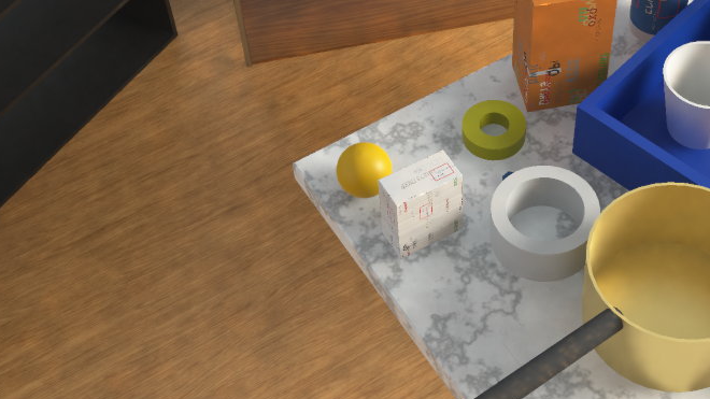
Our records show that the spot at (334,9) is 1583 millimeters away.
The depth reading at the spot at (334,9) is 1583 millimeters.
